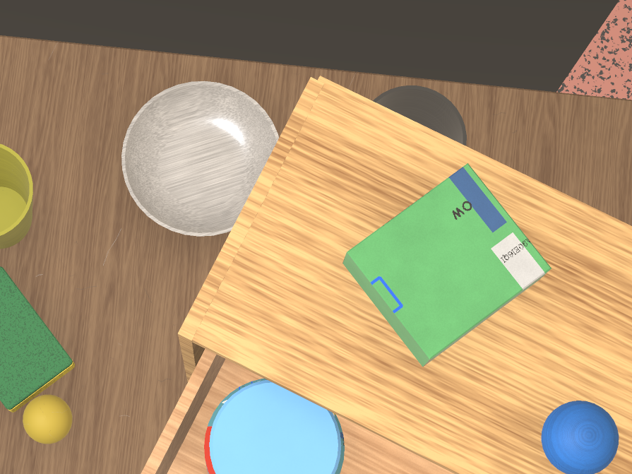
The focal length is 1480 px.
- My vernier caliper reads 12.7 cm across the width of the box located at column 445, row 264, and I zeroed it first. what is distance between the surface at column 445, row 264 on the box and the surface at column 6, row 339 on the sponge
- 70.7 cm
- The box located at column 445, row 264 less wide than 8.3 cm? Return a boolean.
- False
